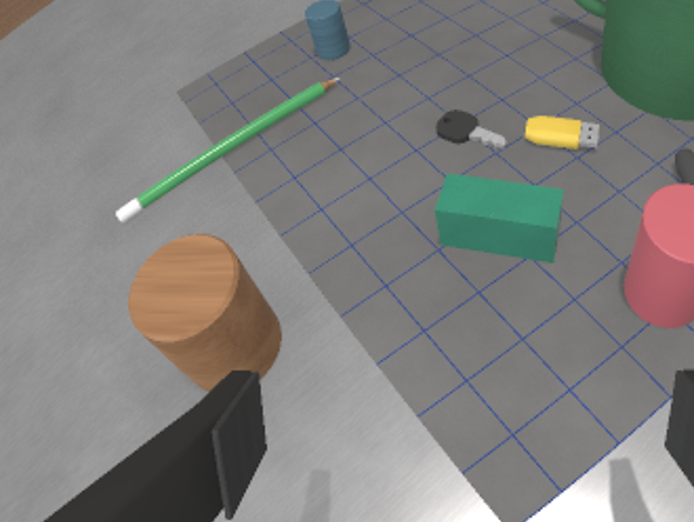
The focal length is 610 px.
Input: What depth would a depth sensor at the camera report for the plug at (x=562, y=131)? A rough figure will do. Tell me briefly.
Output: Approximately 27 centimetres.
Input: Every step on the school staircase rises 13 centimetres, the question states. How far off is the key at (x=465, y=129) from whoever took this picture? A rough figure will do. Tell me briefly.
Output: It's about 29 centimetres away.
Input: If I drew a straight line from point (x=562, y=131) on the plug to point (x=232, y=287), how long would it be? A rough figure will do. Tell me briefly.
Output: Close to 17 centimetres.
